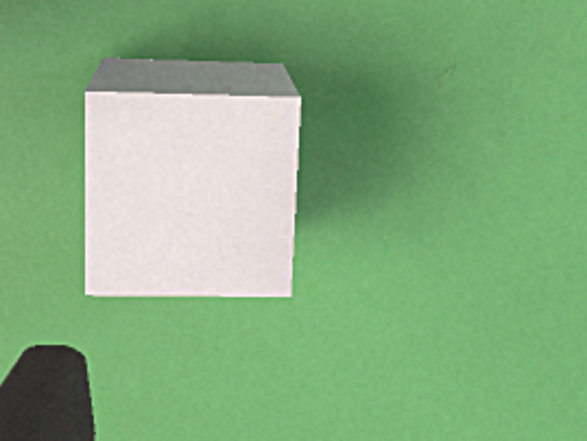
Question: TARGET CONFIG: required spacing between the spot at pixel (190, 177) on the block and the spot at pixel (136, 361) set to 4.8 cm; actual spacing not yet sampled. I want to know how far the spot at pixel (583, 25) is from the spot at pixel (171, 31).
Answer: about 8 cm

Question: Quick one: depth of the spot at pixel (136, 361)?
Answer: about 21.1 cm

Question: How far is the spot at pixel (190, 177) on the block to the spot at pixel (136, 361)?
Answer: about 6 cm

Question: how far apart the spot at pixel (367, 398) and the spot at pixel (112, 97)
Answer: about 9.3 cm

